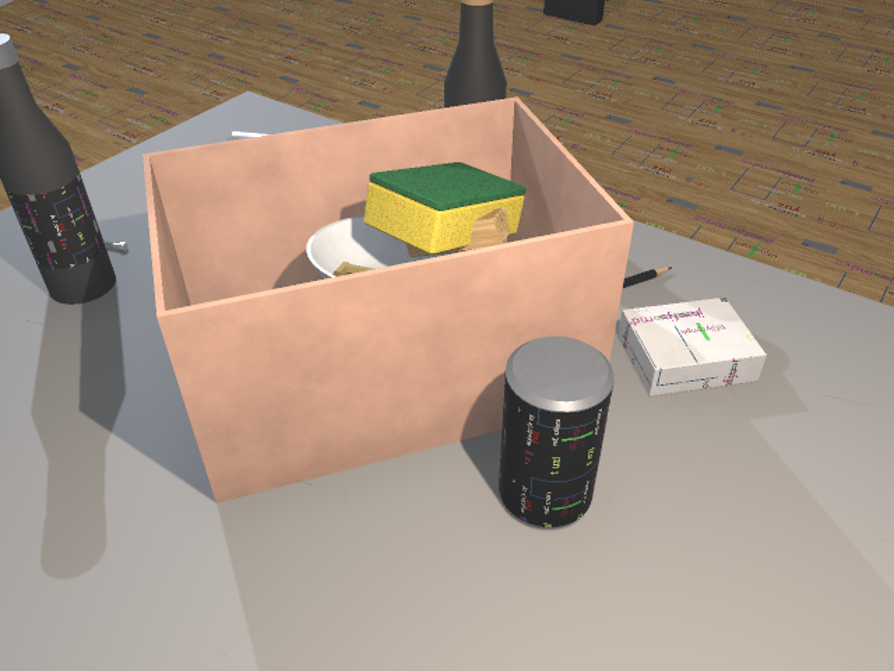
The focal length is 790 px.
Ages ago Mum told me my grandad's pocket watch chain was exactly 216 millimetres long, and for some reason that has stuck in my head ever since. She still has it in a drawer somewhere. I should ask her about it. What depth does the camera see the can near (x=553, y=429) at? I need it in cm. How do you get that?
Physical size ≈ 6.2 cm
Endpoints: (503, 425), (603, 439)
Size in the image = √((603 − 503)² + (439 − 425)²) = 101 px
Distance = focal length × physical size ÷ size in the image = 790 × 6.2 ÷ 101 = 48.5 cm
